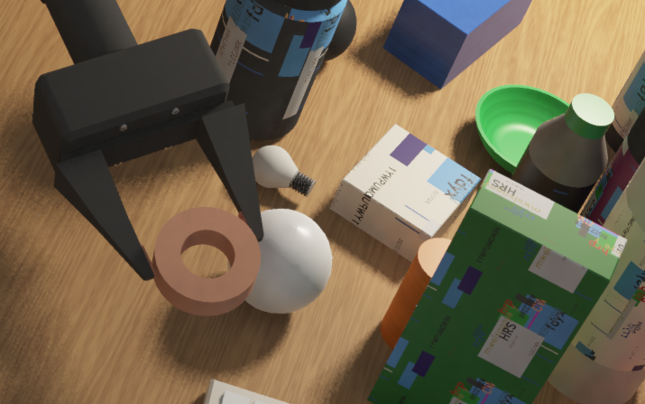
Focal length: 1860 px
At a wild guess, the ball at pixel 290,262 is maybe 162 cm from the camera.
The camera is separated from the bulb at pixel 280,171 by 126 cm.
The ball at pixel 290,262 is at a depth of 115 cm.
